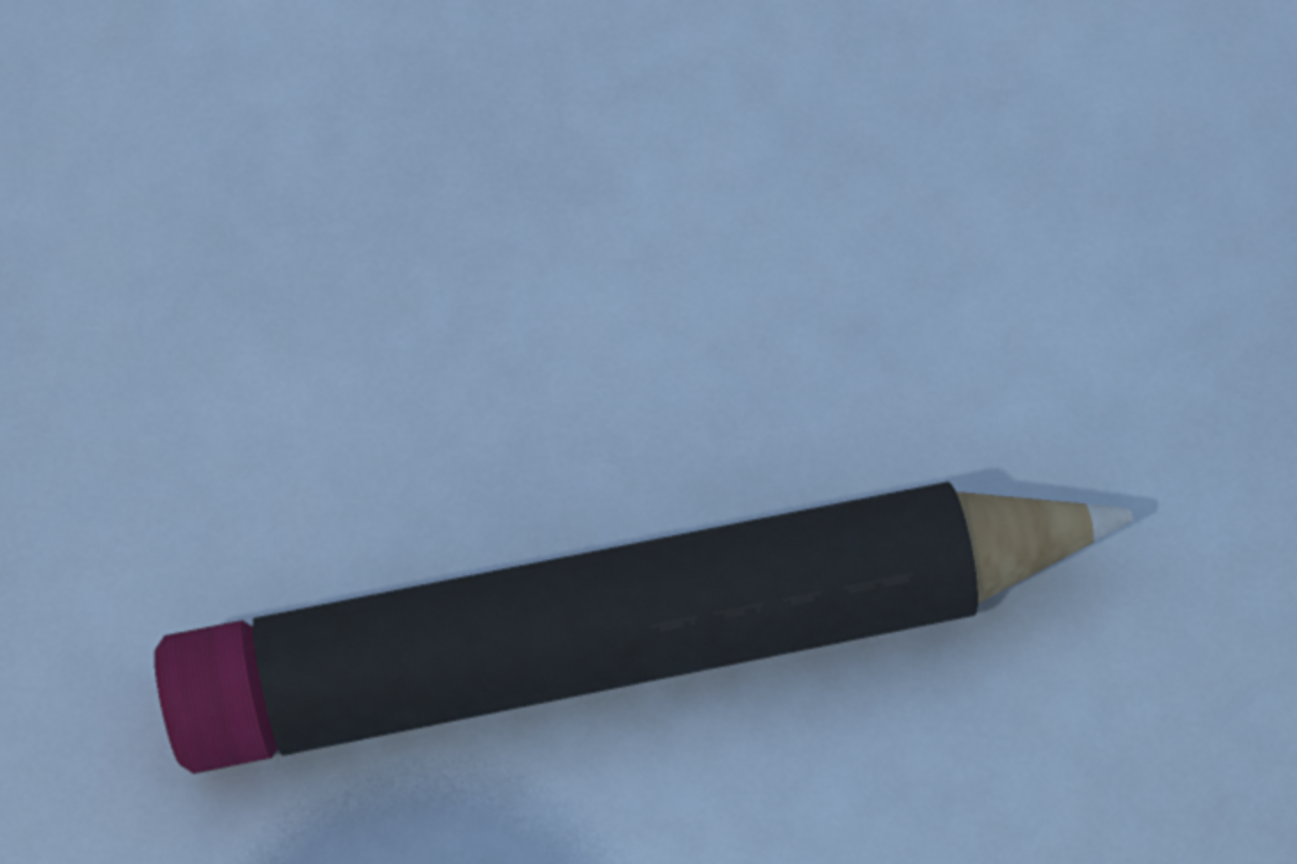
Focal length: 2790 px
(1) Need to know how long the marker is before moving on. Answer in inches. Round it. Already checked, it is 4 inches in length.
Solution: 4 inches end to end.
